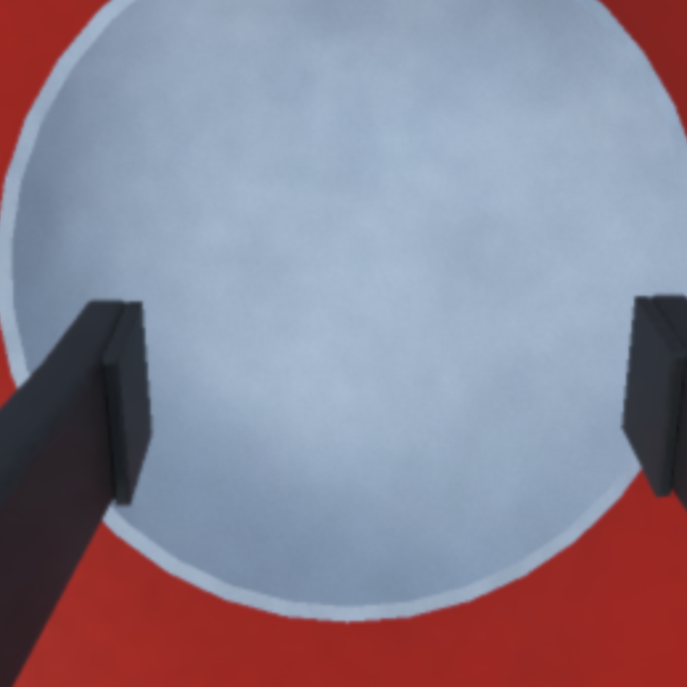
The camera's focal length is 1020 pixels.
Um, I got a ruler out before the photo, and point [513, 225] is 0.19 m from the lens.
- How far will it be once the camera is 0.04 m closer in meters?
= 0.15
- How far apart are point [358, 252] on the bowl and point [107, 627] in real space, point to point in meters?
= 0.082
